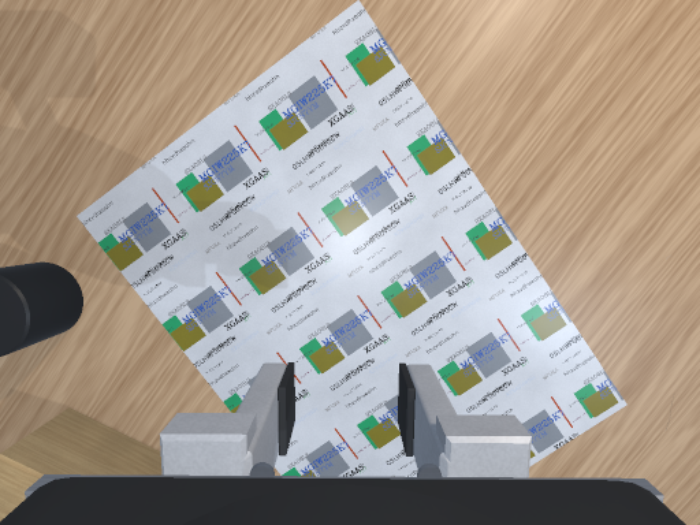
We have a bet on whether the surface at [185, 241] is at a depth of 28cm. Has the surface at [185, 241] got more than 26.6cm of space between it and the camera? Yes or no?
No
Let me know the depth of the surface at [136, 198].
Roughly 22.7cm
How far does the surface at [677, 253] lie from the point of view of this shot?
Roughly 23cm
